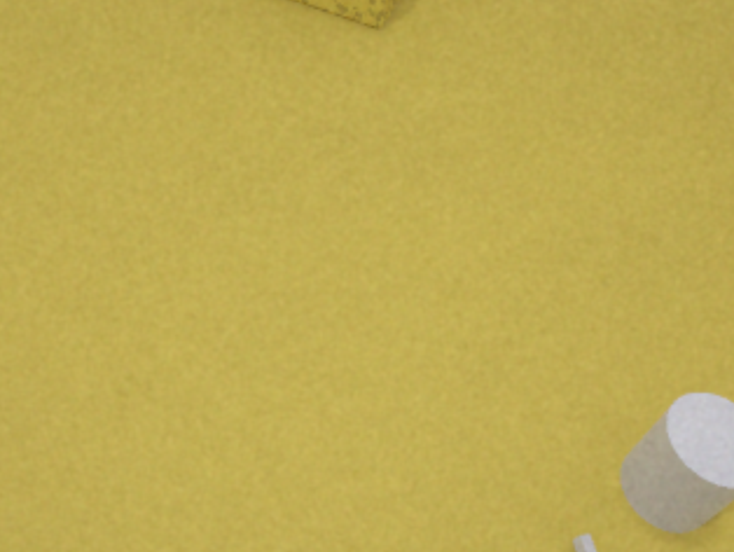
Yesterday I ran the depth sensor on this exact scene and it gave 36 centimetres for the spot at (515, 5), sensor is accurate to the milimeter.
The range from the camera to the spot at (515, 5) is 36 centimetres.
